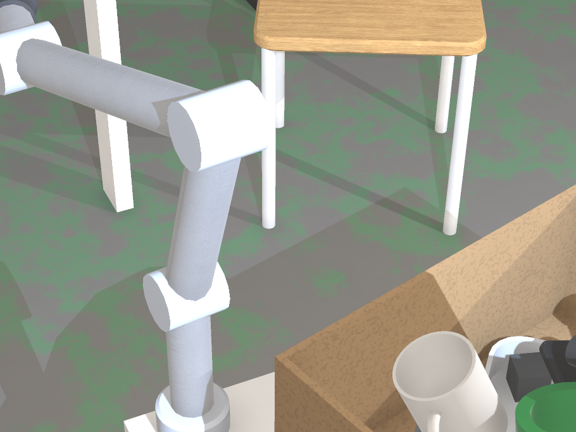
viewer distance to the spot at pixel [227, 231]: 2616 mm
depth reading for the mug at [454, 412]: 1050 mm
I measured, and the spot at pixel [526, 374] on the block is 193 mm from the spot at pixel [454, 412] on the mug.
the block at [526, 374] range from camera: 1221 mm
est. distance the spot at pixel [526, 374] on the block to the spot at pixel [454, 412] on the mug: 193 mm
